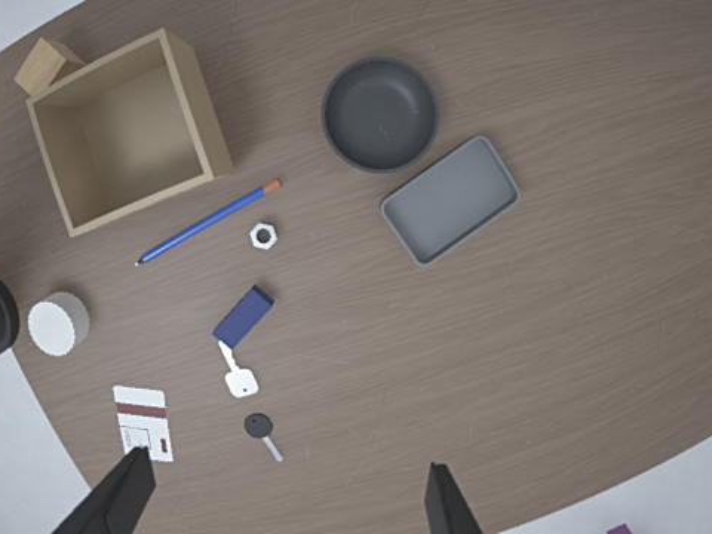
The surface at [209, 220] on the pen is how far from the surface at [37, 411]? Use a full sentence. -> The surface at [209, 220] on the pen and the surface at [37, 411] are 1.549 m apart.
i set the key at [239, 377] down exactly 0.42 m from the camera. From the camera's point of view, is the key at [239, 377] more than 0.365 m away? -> yes
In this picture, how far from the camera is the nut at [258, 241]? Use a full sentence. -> Relative to the camera, the nut at [258, 241] sits at a depth of 0.386 m.
